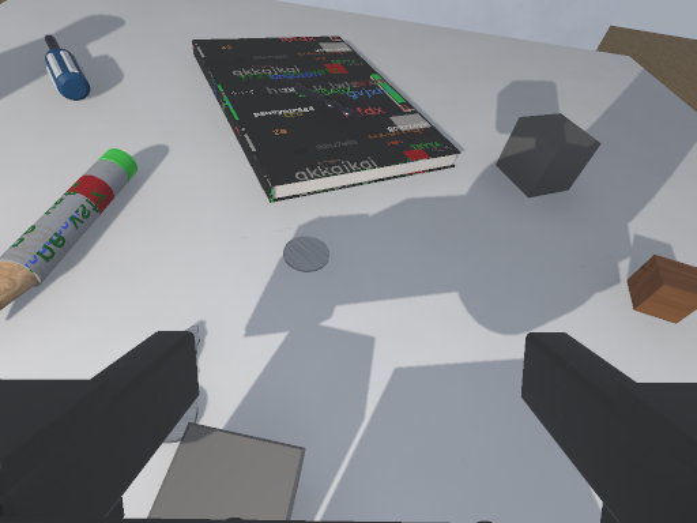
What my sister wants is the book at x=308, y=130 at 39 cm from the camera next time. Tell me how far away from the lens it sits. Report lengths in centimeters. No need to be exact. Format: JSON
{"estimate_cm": 28}
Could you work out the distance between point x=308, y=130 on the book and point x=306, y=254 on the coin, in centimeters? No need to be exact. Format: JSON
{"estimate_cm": 11}
